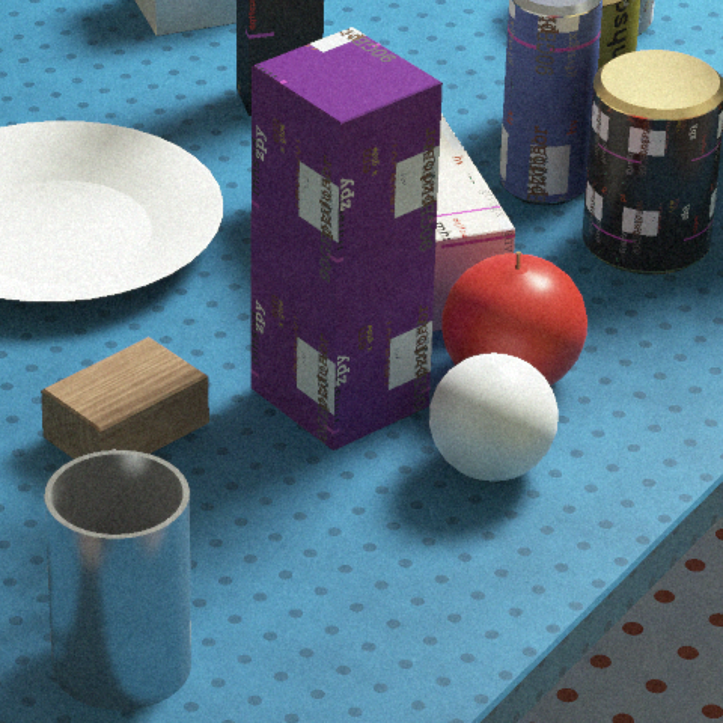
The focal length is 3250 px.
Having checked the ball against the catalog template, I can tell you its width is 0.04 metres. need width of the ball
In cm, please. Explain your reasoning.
Actual span ≈ 4.0 cm, as given
There's nothing to calculate: the width is 4.0 cm.
